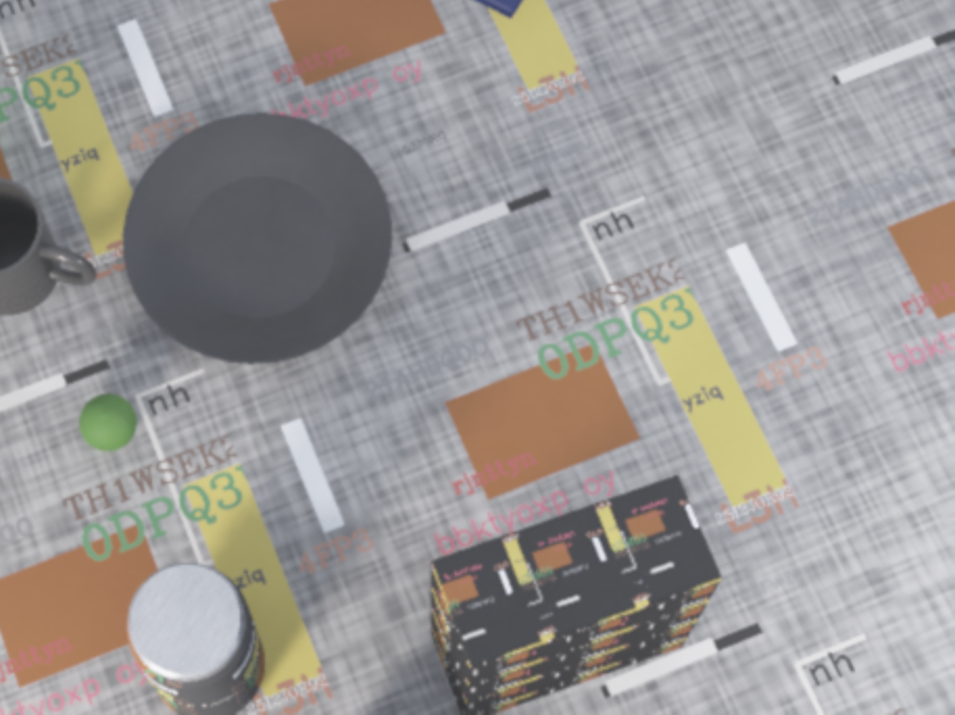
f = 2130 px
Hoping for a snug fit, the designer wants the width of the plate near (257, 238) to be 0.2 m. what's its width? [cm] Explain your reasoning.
Depth ≈ 150.5 cm
Endpoints: (124, 238), (390, 238)
Size in the image = 390 - 124 = 266 px
Actual size = depth × size in the image / focal length = 150.5 × 266 / 2130 = 18.8 cm
